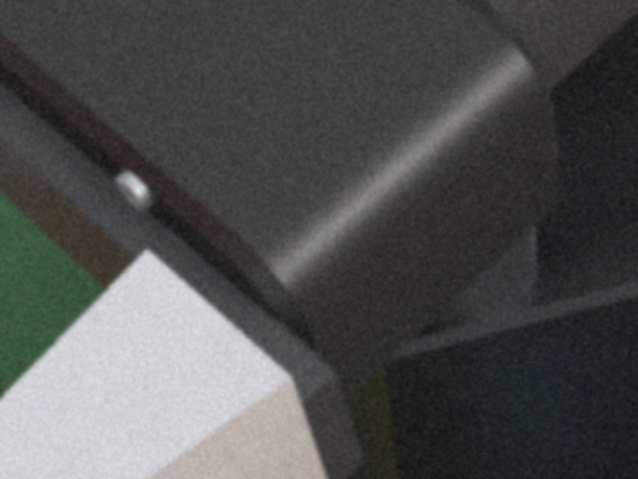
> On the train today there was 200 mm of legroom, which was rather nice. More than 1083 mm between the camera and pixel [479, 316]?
no
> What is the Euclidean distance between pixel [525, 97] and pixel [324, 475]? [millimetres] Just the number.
49
